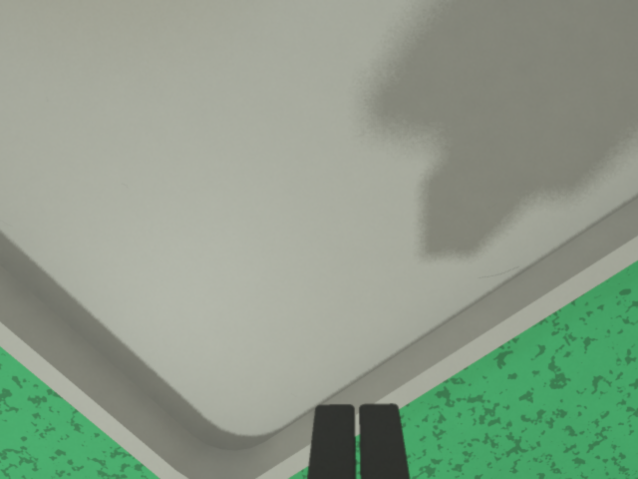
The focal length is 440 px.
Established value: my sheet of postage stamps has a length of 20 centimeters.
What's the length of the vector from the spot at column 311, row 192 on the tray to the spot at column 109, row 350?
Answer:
9.2 centimeters
